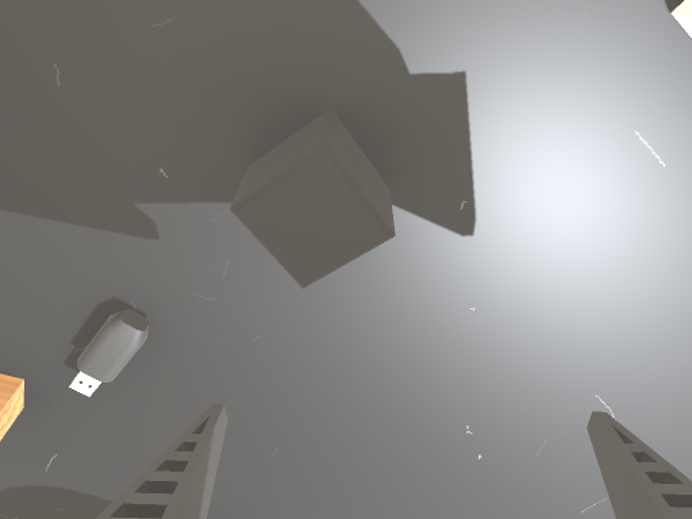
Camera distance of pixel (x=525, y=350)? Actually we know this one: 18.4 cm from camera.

18.4 cm

